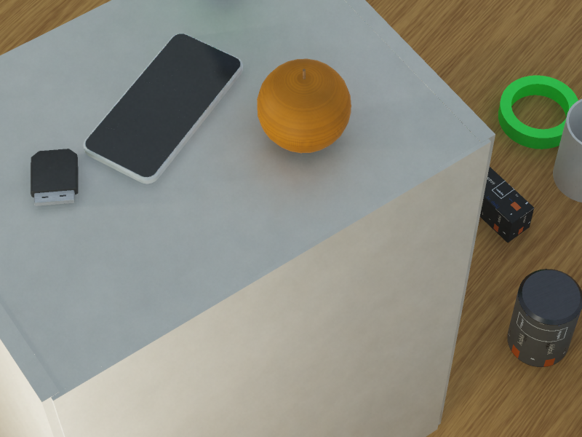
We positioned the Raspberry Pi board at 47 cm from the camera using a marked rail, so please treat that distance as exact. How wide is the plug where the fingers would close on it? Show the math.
Depth ~ 113.9 cm
Opposite edges: (31, 177), (77, 176)
Apparent span = sqrt((77 - 31)**2 + (177 - 176)**2) = 46 px
Focal length ~ 1410 px
True span = depth * apparent span / focal length = 113.9 * 46 / 1410 = 3.7 cm
